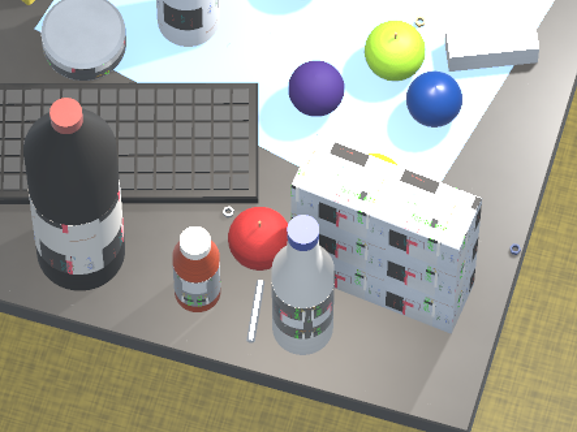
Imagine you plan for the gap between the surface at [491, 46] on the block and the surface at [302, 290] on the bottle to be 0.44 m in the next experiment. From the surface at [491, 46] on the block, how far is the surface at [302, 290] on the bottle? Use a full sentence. The direct distance between the surface at [491, 46] on the block and the surface at [302, 290] on the bottle works out to 0.39 m.
